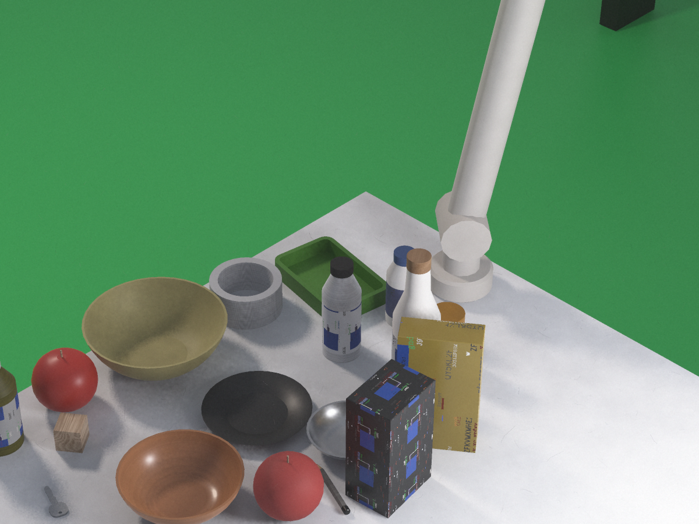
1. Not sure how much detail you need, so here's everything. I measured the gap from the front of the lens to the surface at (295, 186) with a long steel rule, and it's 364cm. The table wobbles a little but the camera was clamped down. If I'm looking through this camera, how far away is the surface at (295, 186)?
364cm.
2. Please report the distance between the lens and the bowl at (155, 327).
204cm.
